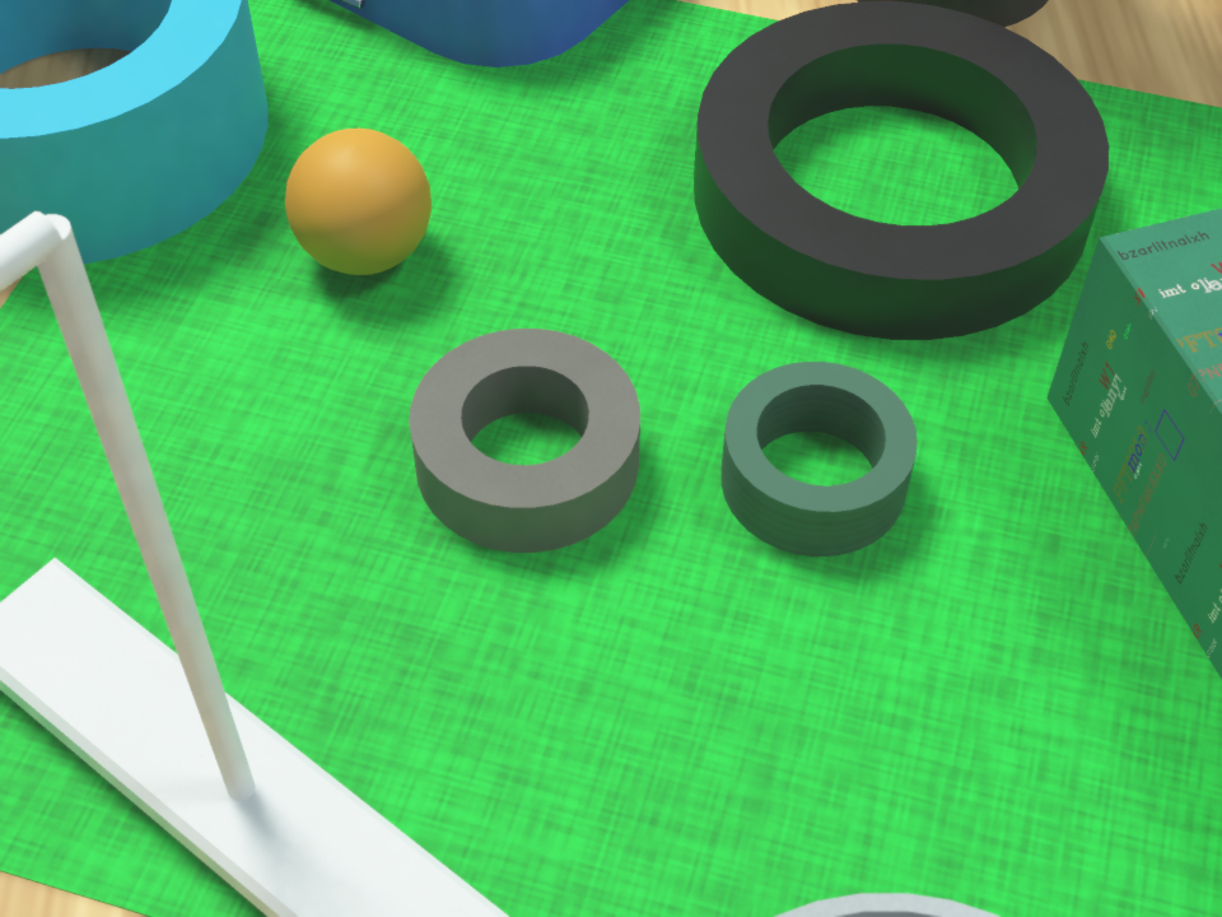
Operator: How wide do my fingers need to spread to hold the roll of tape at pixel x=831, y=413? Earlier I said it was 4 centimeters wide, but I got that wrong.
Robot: The width of the roll of tape at pixel x=831, y=413 is 5 centimeters.
